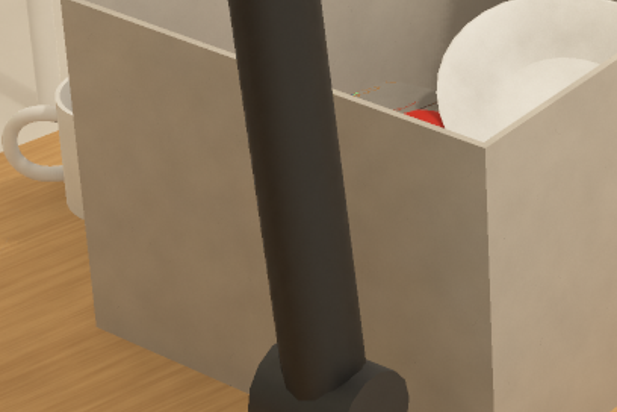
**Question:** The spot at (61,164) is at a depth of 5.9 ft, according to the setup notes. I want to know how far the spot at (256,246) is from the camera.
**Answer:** around 5 ft

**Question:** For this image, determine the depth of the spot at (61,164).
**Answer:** 5.9 ft

